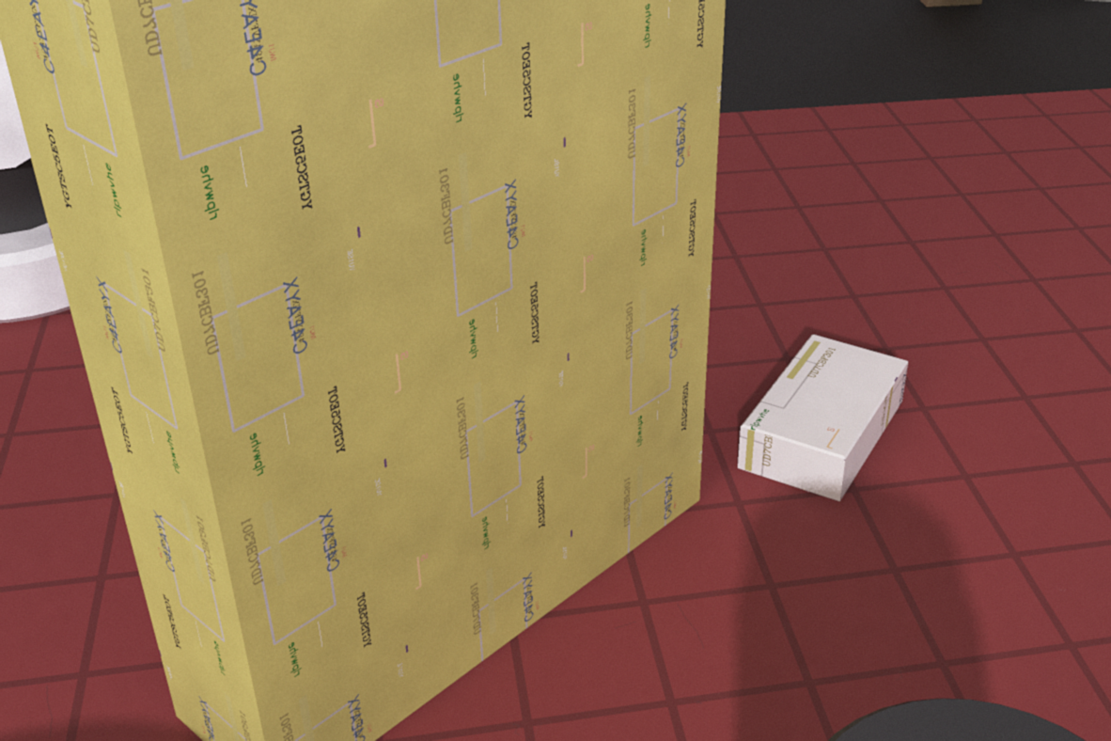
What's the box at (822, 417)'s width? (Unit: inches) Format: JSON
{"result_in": 1.9}
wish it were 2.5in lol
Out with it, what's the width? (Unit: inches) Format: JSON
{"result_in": 1.9}
